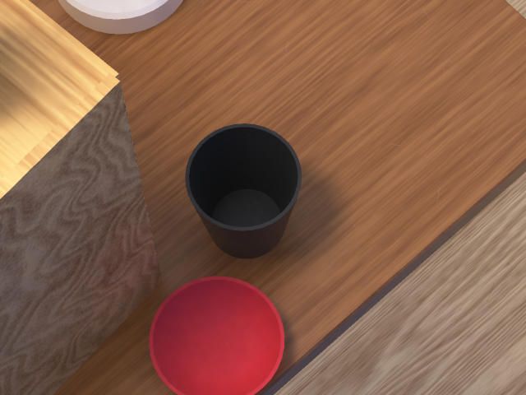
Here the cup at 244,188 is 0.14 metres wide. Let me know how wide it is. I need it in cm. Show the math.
Physical span = 14.0 cm (your figure)
No estimate is needed, so the answer is 14.0 cm.
